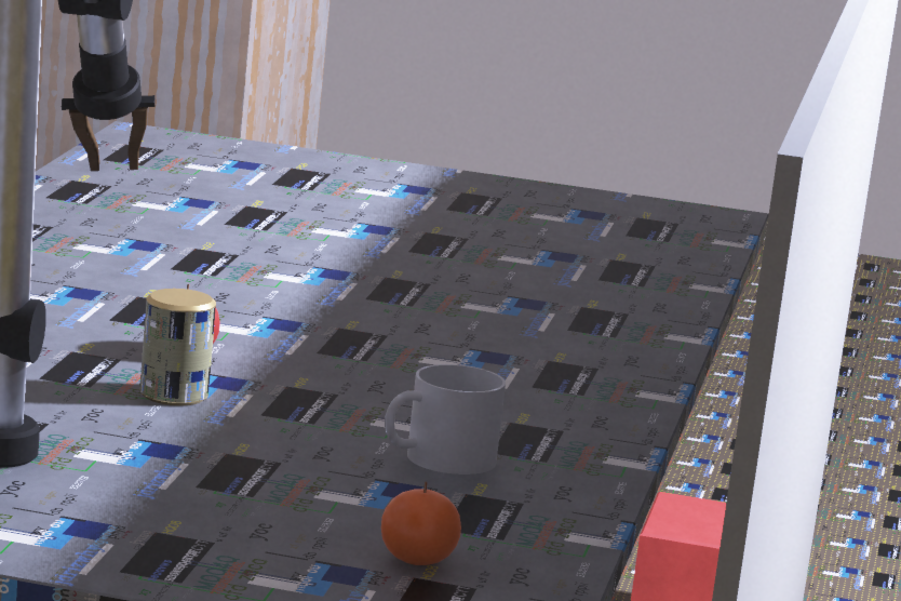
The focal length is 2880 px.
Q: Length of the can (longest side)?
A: The span of the can along its longest direction is 0.12 m.
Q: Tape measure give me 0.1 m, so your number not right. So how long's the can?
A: The true length of the can, not its pixel size, is 0.1 m.
